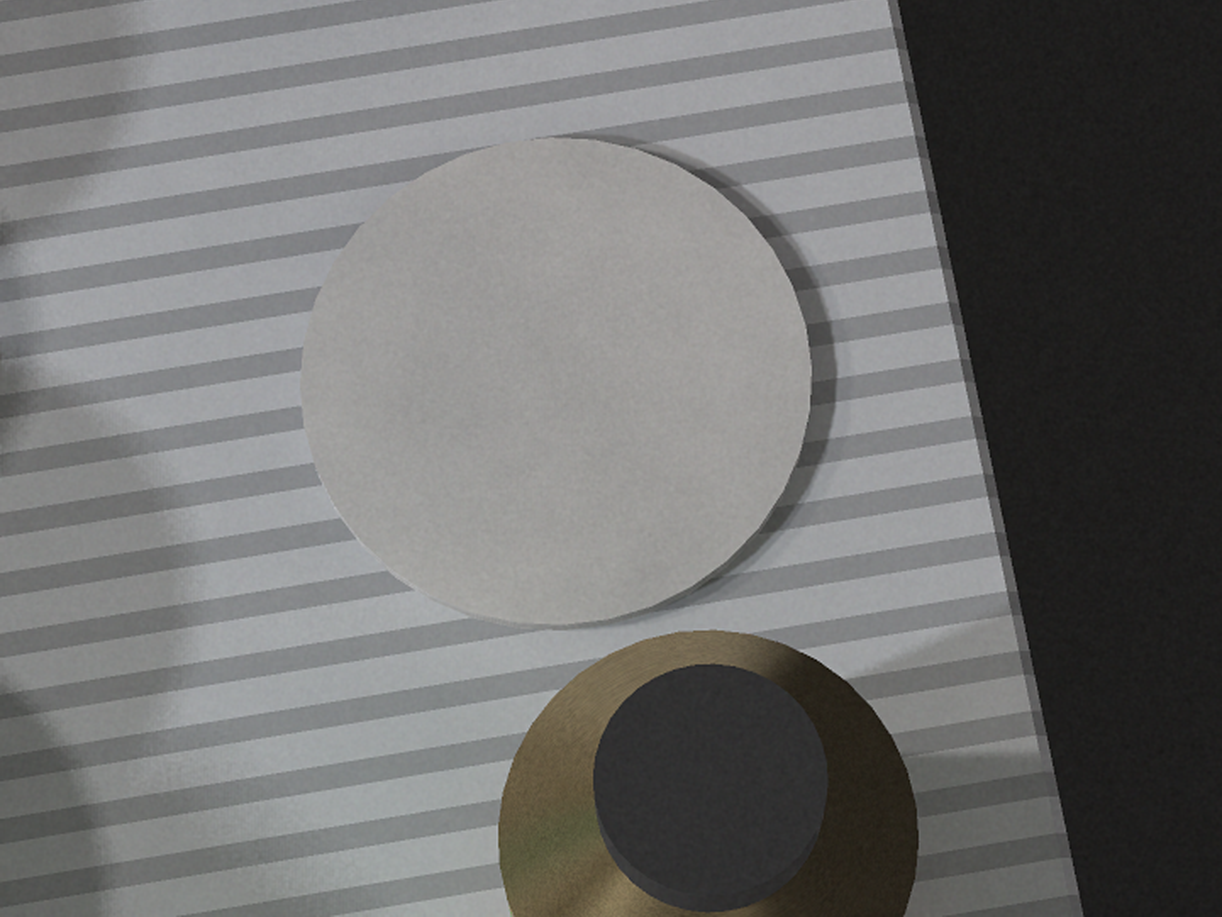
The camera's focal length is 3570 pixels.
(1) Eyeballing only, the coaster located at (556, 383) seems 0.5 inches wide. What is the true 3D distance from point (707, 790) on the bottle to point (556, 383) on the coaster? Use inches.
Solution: 6.2
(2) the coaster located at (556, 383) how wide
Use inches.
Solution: 3.4
